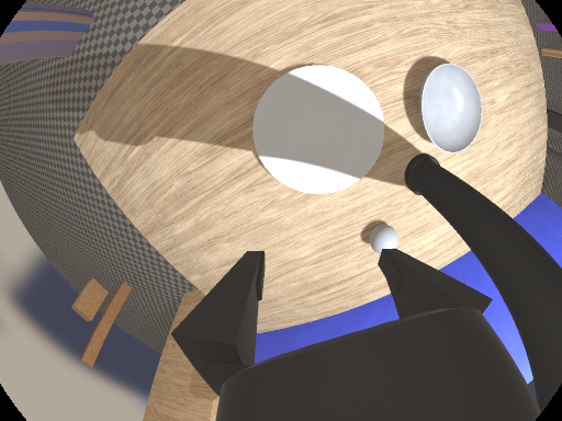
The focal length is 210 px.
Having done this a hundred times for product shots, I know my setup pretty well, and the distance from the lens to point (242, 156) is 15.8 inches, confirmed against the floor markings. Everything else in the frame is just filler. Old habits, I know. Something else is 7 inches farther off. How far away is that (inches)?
22.8

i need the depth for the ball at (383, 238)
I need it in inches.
16.8

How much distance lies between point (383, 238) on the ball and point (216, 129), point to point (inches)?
16.9

